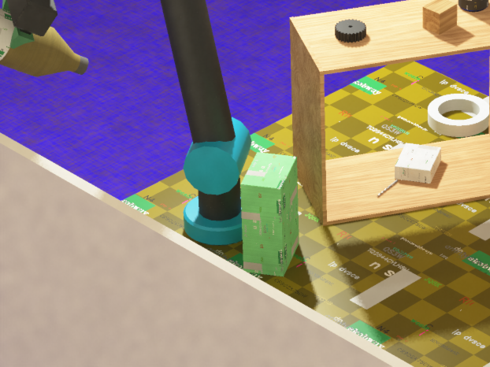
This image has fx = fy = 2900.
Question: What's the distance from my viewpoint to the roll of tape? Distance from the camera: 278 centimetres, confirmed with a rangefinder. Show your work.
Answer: Depth ≈ 278.0 cm (given)
No estimate is needed, so the answer is 278.0 cm.
